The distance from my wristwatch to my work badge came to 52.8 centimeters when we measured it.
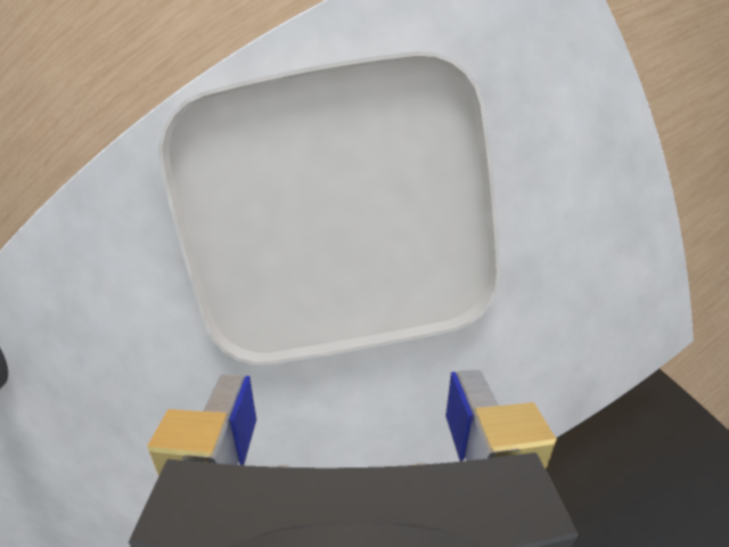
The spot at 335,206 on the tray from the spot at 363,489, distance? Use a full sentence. Between the spot at 335,206 on the tray and the spot at 363,489, the distance is 27.3 centimeters.
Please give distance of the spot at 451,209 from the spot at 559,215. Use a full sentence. The Euclidean distance from the spot at 451,209 to the spot at 559,215 measures 11.1 centimeters.
